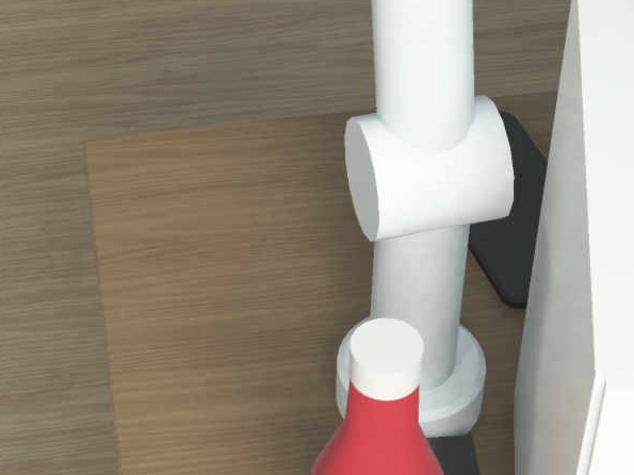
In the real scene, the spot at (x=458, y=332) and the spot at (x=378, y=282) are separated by 0.092m, point to point.
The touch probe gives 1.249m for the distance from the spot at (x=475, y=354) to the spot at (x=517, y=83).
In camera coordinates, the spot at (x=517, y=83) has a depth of 2.234m.
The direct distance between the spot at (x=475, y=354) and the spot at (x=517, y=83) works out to 1.249m.
